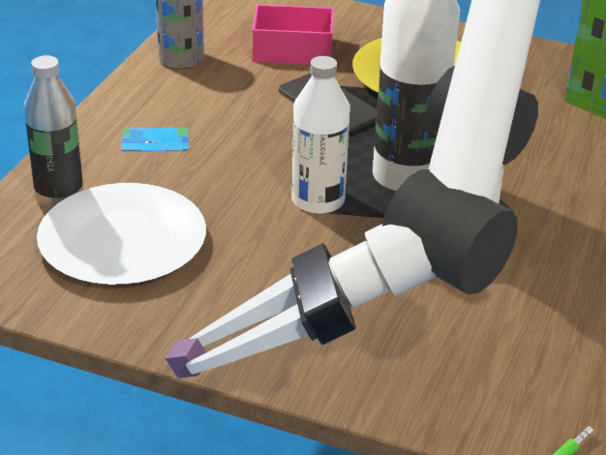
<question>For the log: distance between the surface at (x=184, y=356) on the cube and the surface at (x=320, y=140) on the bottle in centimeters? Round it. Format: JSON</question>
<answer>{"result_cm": 40}</answer>
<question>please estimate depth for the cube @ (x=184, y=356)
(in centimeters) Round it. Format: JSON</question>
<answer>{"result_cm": 116}</answer>
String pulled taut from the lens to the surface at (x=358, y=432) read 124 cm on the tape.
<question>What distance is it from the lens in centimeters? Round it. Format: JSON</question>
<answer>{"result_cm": 124}</answer>
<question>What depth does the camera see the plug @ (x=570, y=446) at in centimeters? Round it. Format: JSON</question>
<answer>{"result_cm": 122}</answer>
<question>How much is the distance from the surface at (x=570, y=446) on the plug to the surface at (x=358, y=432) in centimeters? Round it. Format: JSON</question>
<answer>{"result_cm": 20}</answer>
